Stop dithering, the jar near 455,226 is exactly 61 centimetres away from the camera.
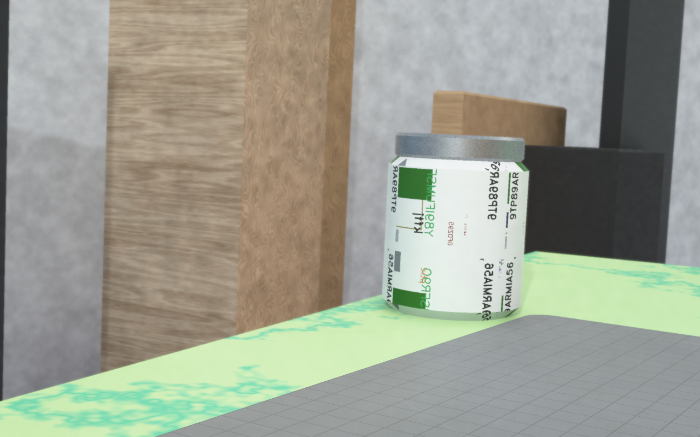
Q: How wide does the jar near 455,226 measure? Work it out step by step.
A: Distance from the camera ≈ 61.0 cm (as stated)
Opposite edges: (385, 223), (525, 230)
Size in pixels = √((525 - 385)² + (230 - 223)²) = 140 px
Focal length ≈ 1010 px
True size = distance from the camera × size in pixels / focal length = 61.0 × 140 / 1010 = 8.5 cm
